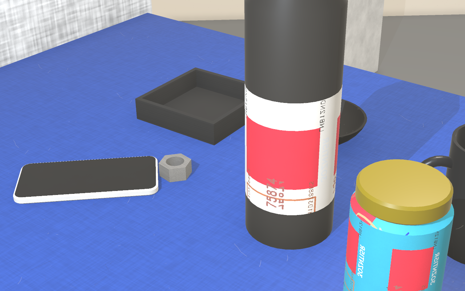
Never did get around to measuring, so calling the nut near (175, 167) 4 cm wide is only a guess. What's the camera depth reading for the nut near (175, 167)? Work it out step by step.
Actual span: about 3.6 cm
Edges: (159, 169), (191, 166)
Span in pixels = sqrt((191 - 159)^2 + (169 - 166)^2) = 32 px
Focal length: about 710 px
Distance = focal length * actual span / span in pixels = 710 * 3.6 / 32 = 79.9 cm
